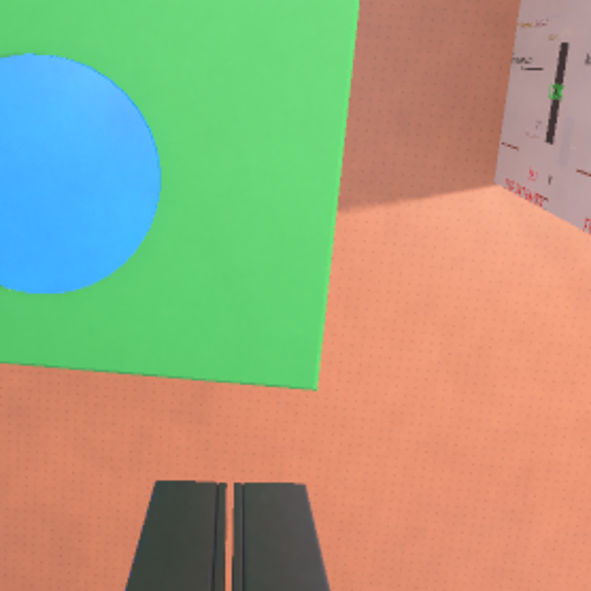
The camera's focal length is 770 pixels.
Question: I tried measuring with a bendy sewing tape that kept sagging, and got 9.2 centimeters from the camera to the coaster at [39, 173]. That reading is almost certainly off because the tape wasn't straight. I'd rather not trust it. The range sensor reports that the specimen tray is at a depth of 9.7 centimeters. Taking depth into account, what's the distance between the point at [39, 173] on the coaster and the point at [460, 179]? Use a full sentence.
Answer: The 3D distance between the point at [39, 173] on the coaster and the point at [460, 179] comes to 90.2 centimeters.

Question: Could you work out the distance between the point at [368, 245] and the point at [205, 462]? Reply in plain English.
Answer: Straight-line distance, the point at [368, 245] to the point at [205, 462]: 43.1 centimeters.

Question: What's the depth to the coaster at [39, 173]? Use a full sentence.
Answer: The camera is separated from the coaster at [39, 173] by 31.5 centimeters.

